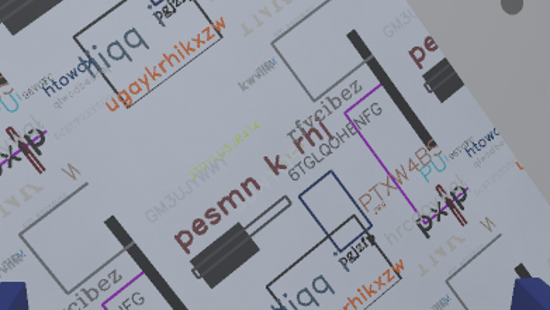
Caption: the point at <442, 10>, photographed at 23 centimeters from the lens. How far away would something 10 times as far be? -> 230 centimeters
